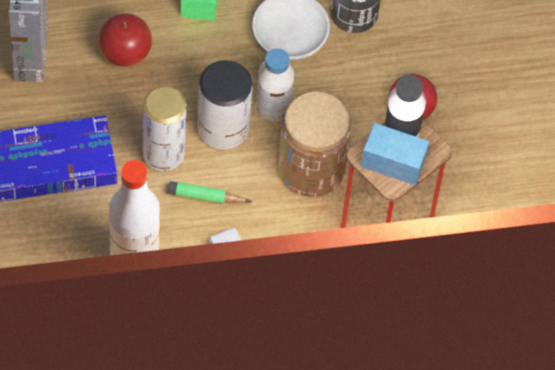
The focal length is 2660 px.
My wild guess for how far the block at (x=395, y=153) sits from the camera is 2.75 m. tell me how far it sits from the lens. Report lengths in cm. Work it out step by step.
Real size ≈ 7.1 cm
Edge pixels: (366, 144), (424, 163)
Size in pixels = √((424 - 366)² + (163 - 144)²) = 61 px
Depth = focal length · real size / size in pixels = 2660 · 7.1 / 61 = 309.6 cm
